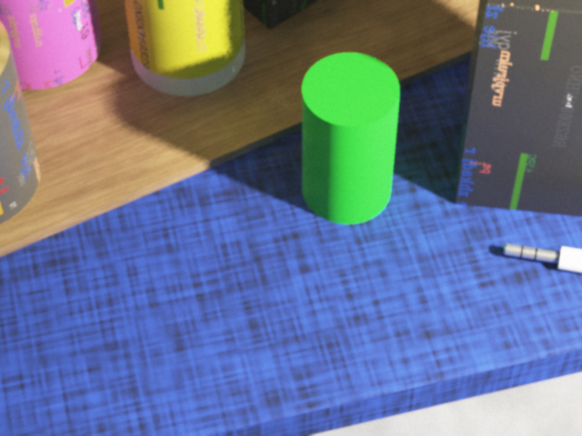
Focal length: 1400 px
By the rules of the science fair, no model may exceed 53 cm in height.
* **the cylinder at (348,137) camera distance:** 70.9 cm
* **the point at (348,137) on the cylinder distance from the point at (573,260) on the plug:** 14 cm
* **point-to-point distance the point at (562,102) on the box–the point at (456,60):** 14.8 cm
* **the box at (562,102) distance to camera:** 69.7 cm
